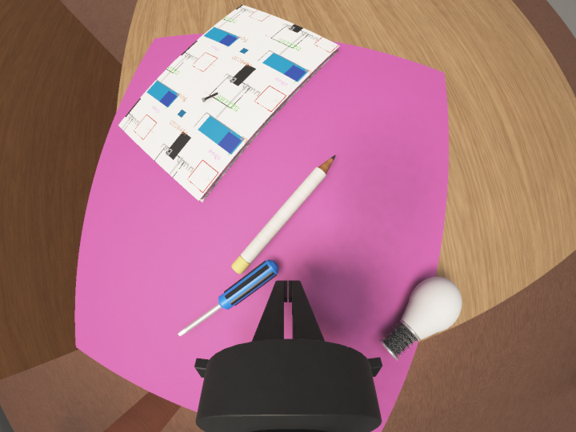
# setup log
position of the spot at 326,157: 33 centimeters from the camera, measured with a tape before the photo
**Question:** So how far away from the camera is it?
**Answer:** 33 centimeters

